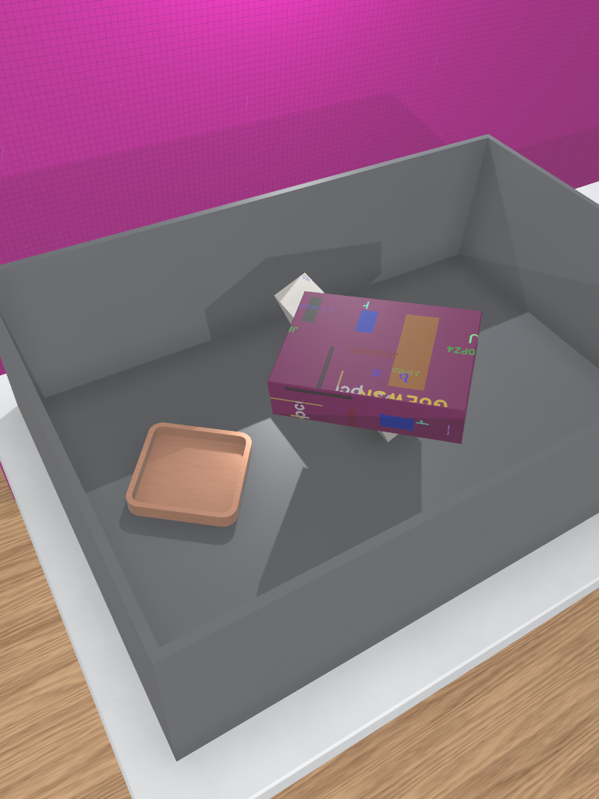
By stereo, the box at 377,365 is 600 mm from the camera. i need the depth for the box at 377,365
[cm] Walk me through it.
Distance from the camera ≈ 60.0 cm, as given
There's nothing to calculate: the depth is 60.0 cm.
